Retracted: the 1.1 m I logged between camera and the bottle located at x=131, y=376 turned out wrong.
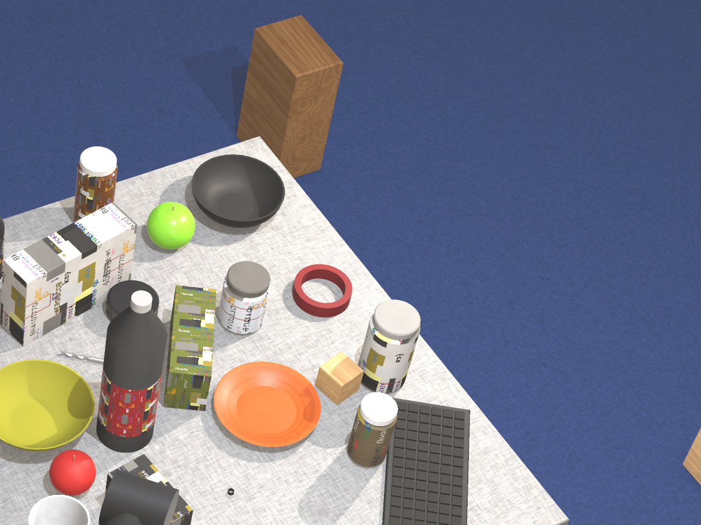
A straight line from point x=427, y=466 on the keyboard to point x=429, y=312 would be 1.44 m long.
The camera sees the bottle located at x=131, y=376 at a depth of 2.7 m.
